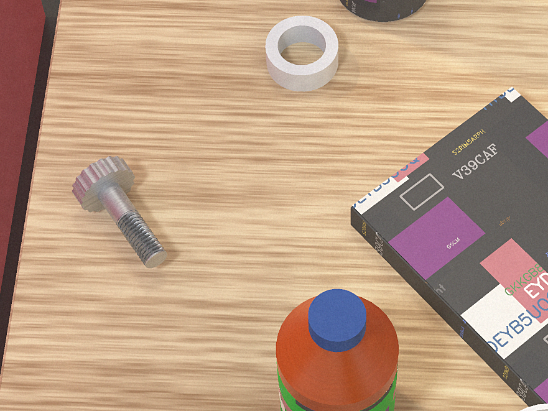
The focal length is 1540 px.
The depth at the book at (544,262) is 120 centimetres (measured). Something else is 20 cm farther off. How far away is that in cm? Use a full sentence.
That comes to 140 cm.
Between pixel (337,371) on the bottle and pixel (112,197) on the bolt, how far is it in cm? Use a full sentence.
Measured point to point, pixel (112,197) on the bolt and pixel (337,371) on the bottle are 28.8 cm apart.
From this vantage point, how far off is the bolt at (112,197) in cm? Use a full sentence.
The bolt at (112,197) has a depth from the camera of 123.8 cm.
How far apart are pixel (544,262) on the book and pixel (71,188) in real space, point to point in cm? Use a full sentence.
Measured in 3D, the distance from pixel (544,262) on the book to pixel (71,188) is 39.4 cm.
